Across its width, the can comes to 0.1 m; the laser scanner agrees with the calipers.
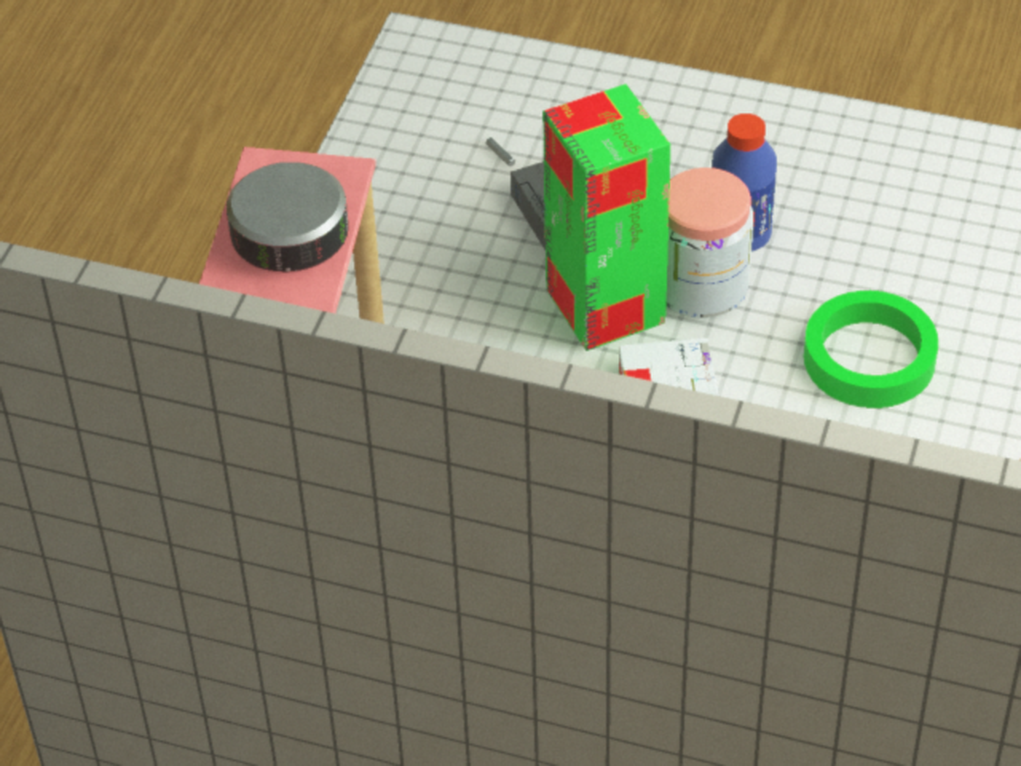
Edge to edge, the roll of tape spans 0.12 m.
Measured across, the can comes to 0.1 m.
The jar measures 0.08 m across.
